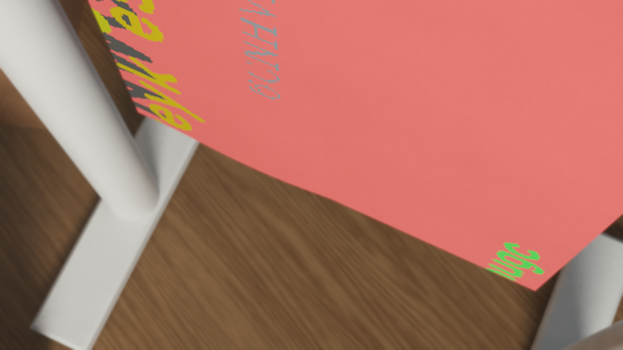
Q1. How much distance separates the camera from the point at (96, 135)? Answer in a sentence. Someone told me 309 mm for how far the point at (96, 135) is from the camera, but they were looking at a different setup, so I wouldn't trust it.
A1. The distance between the lens and the point at (96, 135) is 352 mm.

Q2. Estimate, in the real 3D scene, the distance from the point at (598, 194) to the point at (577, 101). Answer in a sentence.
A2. The point at (598, 194) and the point at (577, 101) are 33 mm apart.

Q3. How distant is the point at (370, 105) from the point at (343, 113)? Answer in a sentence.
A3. The straight-line distance between the point at (343, 113) and the point at (370, 105) is 10 mm.

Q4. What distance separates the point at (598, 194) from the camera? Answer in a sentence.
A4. The point at (598, 194) has a depth from the camera of 169 mm.

